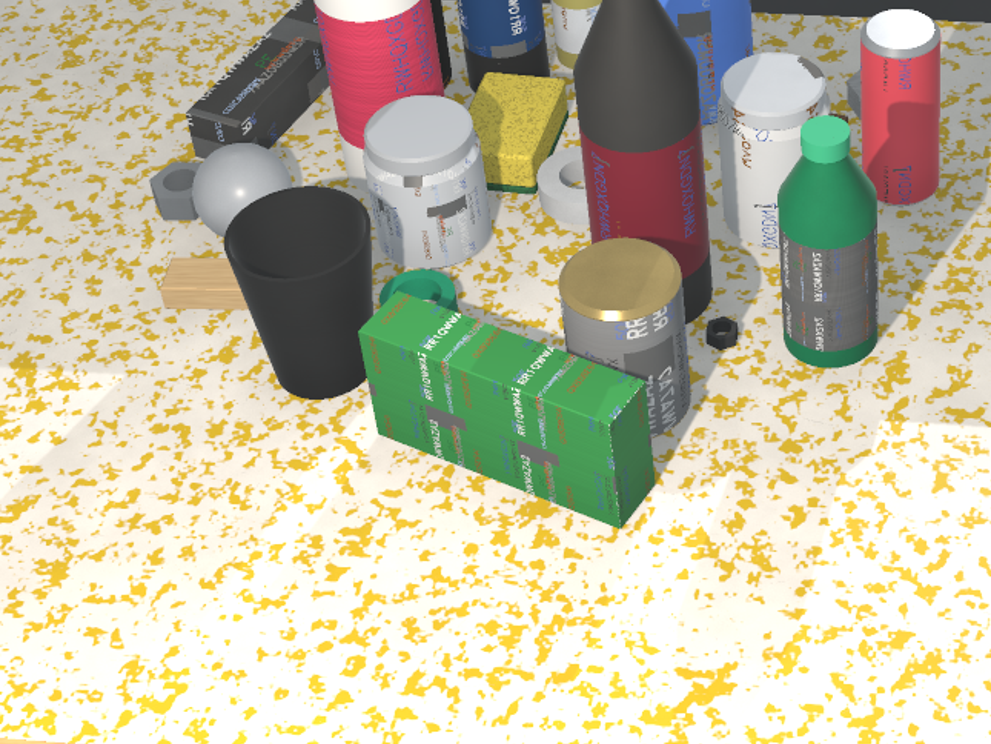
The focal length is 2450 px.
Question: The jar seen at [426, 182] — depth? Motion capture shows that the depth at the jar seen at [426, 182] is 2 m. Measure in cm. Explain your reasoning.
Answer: Distance from the camera ≈ 200.0 cm (given)
There's nothing to calculate: the depth is 200.0 cm.
